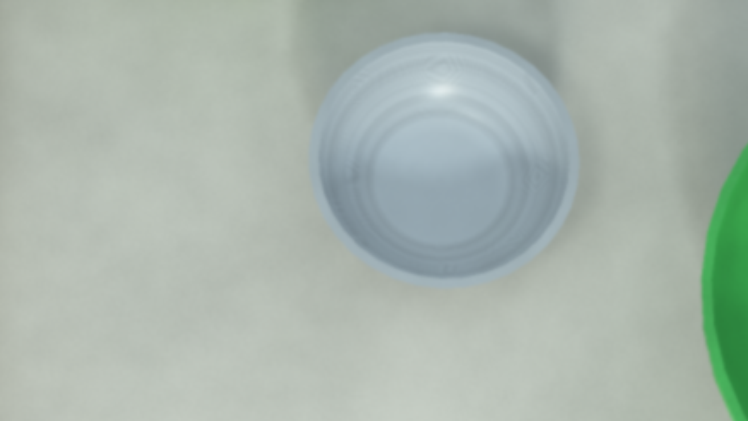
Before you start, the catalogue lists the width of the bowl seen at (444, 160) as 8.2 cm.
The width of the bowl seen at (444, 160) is 8.2 cm.
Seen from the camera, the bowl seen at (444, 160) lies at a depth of 60 cm.
